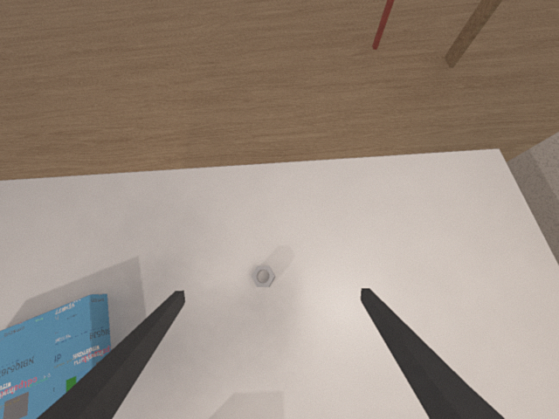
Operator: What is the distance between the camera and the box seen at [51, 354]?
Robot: About 22.6 centimeters from the camera.
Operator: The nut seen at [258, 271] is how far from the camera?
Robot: Roughly 25.6 centimeters.
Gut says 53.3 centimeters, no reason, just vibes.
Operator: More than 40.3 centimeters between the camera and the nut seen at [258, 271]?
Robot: No
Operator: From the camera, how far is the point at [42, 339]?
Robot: Roughly 23.2 centimeters.
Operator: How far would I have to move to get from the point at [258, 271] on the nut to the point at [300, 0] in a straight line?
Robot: They're about 276.3 centimeters apart.
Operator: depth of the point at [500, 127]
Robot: Maybe 131.3 centimeters.
